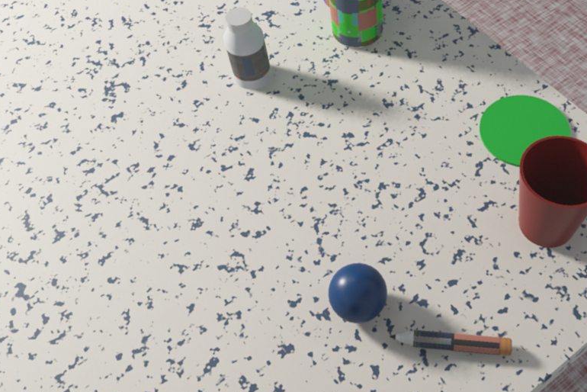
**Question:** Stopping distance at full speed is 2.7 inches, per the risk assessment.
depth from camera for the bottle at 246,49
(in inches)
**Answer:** 31.9 inches

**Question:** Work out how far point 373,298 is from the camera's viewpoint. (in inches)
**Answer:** 25.5 inches

